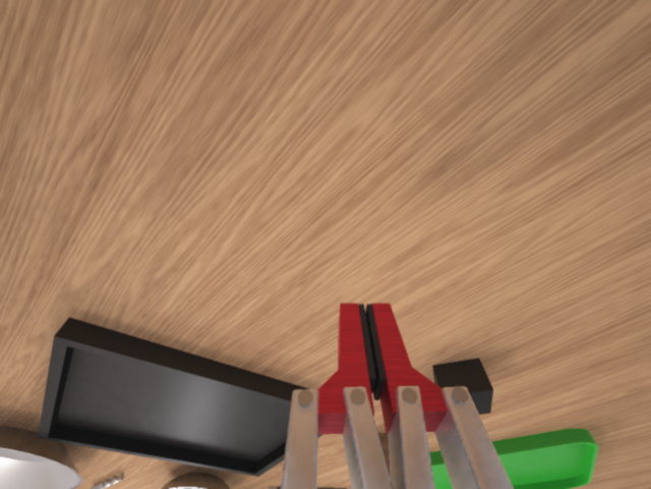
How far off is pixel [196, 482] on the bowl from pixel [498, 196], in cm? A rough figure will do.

43

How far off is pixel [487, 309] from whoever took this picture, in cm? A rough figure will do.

19

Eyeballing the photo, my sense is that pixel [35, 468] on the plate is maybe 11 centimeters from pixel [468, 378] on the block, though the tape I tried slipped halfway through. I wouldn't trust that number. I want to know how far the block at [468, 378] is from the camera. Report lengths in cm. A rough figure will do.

22

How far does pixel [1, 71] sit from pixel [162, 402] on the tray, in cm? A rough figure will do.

25

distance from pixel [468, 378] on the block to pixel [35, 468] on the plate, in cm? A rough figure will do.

47

